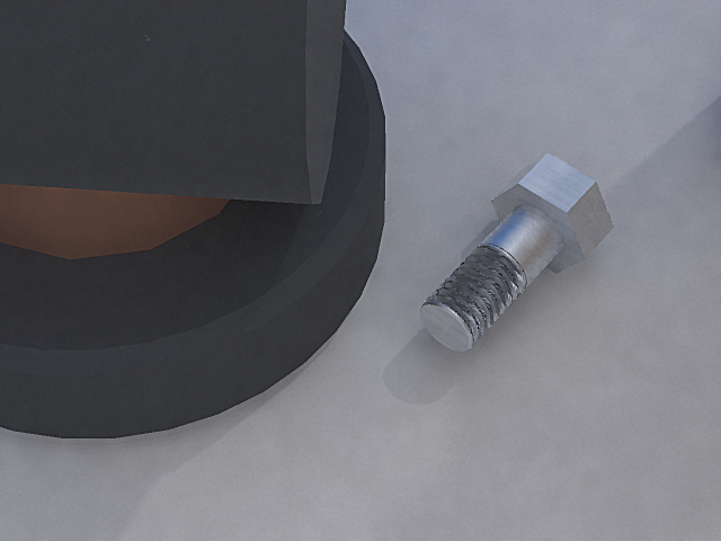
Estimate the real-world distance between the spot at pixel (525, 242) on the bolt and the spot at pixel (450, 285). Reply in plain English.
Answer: About 0.022 metres.
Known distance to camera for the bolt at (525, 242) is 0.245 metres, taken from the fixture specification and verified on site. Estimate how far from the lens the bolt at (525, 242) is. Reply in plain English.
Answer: Using the given value, 0.245 metres.
